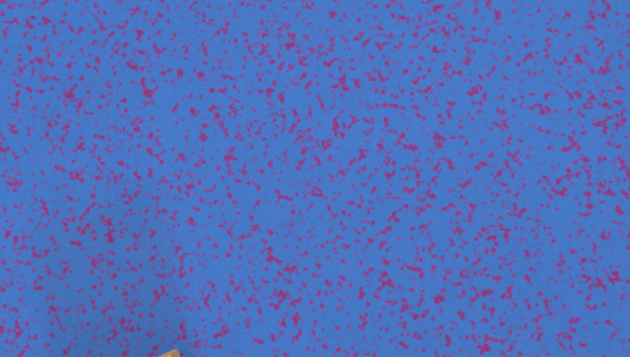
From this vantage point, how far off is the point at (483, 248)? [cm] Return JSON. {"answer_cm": 30.8}
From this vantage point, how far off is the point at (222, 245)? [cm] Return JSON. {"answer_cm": 30.1}
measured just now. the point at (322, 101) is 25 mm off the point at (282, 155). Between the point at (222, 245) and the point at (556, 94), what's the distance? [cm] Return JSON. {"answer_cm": 13.2}
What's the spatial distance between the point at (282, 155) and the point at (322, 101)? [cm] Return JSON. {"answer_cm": 2.5}
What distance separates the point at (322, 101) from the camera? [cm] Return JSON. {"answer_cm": 31.5}
